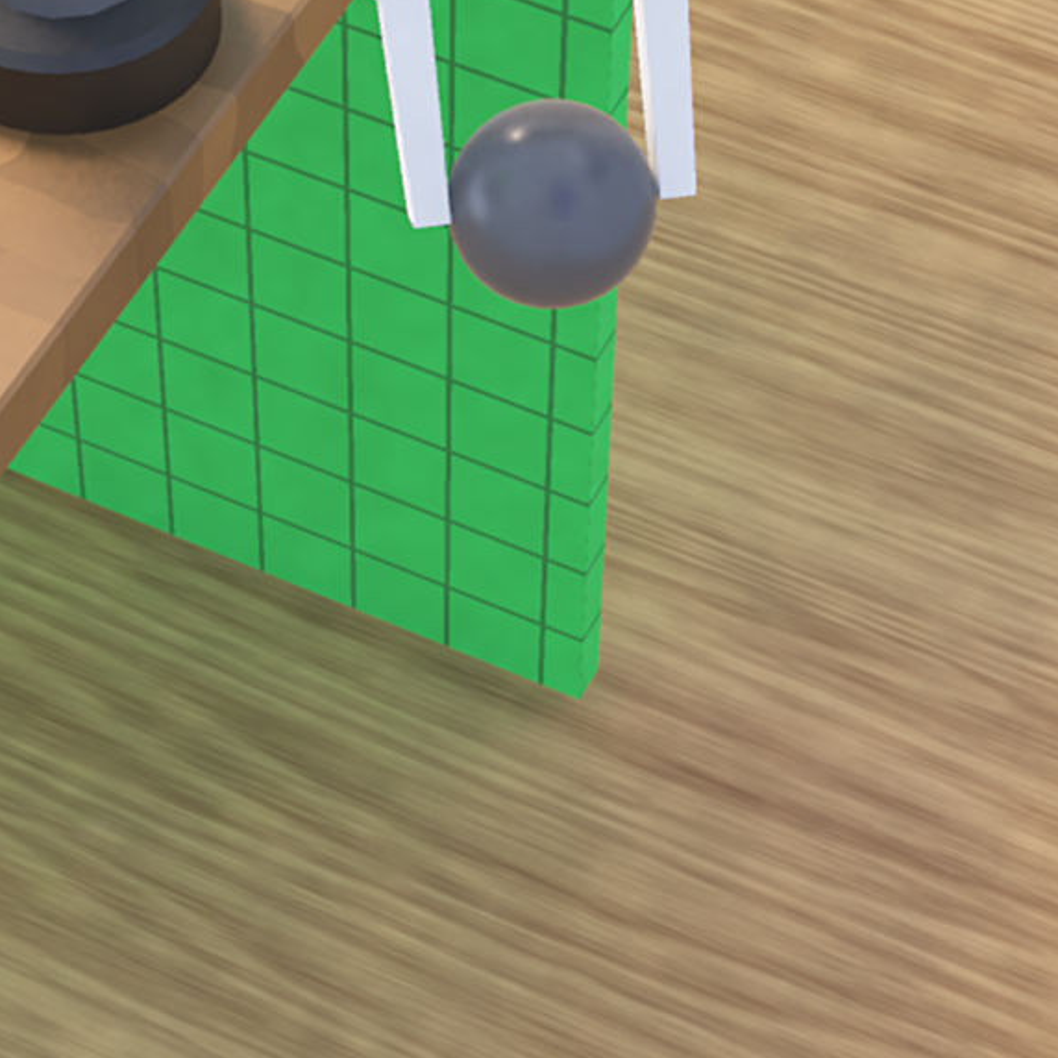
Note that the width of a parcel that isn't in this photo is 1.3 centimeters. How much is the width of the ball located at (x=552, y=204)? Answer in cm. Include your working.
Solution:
Depth ≈ 85.8 cm
Edges: (450, 204), (655, 204)
Size in pixels = 655 - 450 = 205 px
Focal length ≈ 4270 px
Physical size = depth * size in pixels / focal length = 85.8 * 205 / 4270 = 4.1 cm
